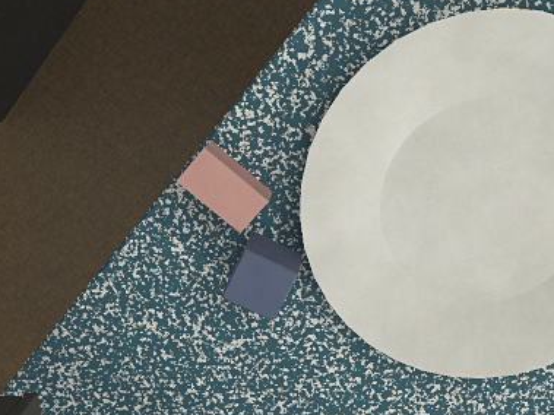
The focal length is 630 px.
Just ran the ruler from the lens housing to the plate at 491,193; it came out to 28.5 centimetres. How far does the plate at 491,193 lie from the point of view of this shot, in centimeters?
28.5 centimetres.
